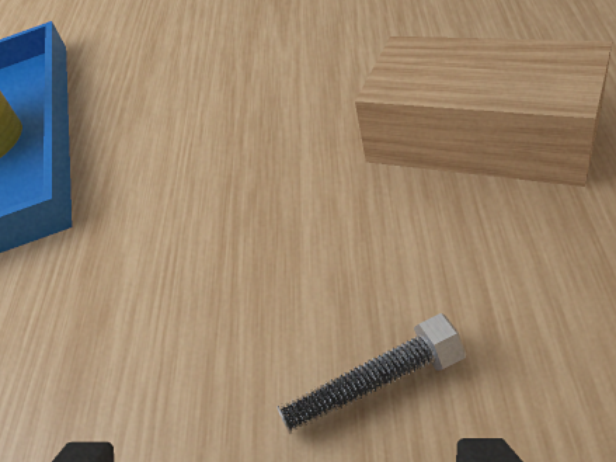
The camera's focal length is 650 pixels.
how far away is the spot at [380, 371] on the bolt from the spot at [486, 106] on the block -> approx. 107 mm
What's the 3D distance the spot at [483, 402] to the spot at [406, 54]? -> approx. 148 mm
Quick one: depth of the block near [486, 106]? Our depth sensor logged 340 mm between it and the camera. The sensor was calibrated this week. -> 340 mm
